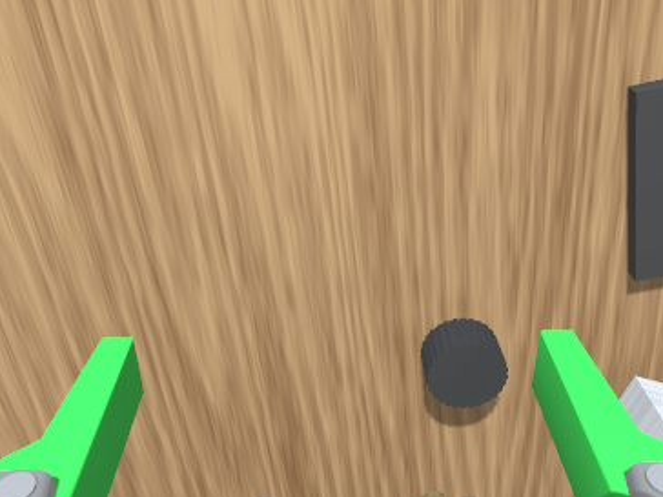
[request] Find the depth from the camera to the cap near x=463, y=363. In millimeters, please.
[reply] ~206 millimeters.
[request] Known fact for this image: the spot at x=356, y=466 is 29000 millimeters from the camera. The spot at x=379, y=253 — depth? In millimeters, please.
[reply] ~202 millimeters.
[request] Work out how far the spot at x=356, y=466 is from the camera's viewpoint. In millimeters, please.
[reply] About 245 millimeters, going by the photo. Is 29000 millimeters a typo?
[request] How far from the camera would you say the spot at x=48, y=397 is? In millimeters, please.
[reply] ~225 millimeters.
